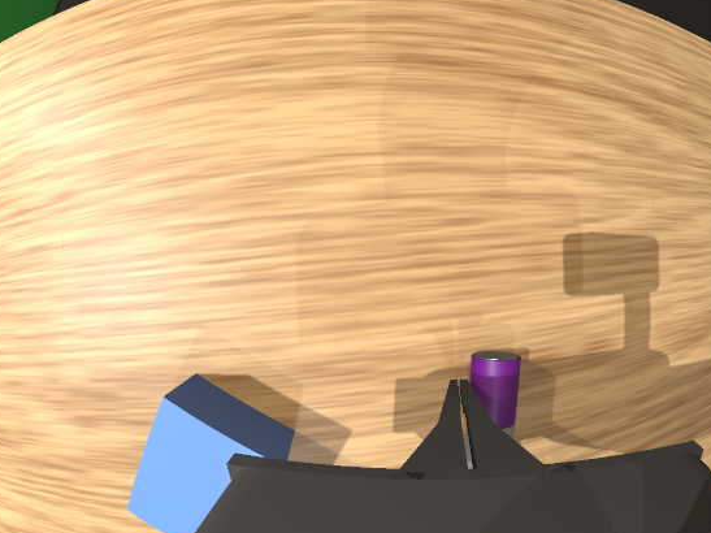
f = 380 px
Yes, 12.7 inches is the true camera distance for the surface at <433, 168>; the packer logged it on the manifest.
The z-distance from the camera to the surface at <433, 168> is 12.7 inches.
